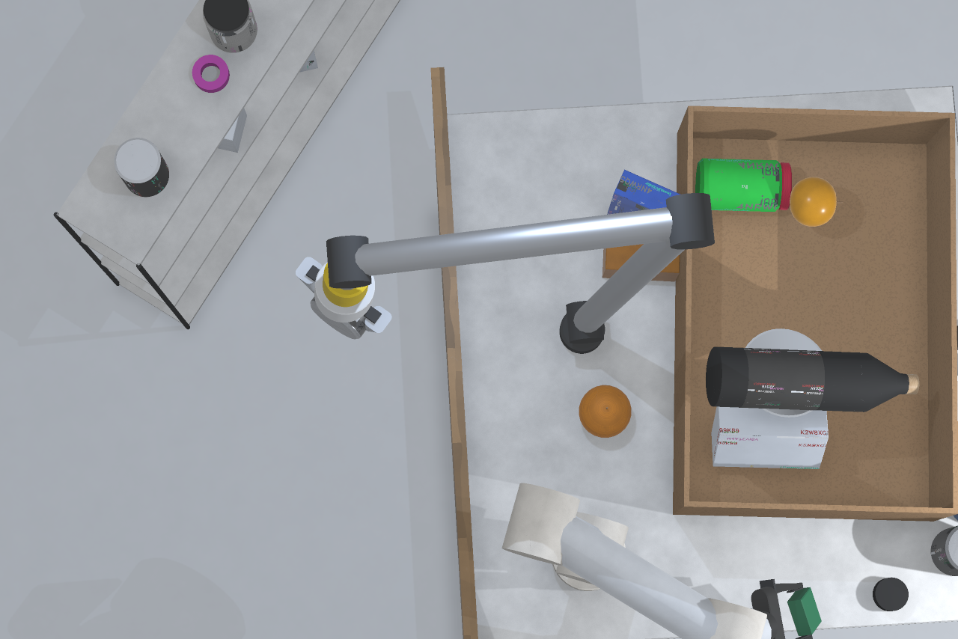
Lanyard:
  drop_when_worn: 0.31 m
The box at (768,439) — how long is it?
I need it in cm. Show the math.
Depth ~ 326.2 cm
Endpoints: (711, 436), (827, 439)
Size in the image = sqrt((827 - 711)**2 + (439 - 436)**2) = 116 px
Focal length ~ 2180 px
Real size = depth * size in the image / focal length = 326.2 * 116 / 2180 = 17.4 cm
